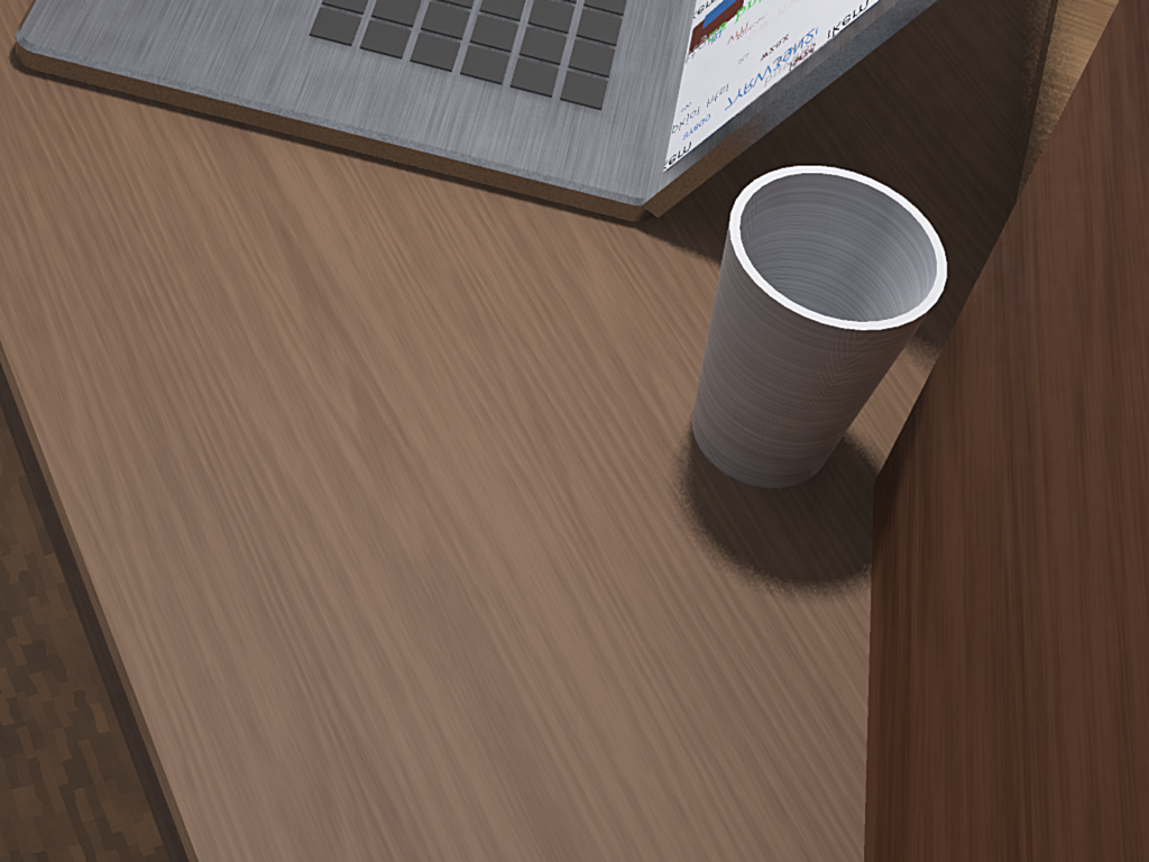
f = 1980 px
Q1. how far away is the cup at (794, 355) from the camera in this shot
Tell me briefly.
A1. It's 59.1 cm away.

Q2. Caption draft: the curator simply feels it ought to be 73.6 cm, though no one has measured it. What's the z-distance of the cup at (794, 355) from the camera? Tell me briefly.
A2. Maybe 59.1 cm.

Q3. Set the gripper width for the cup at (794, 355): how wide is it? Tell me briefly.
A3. About 6 cm across.

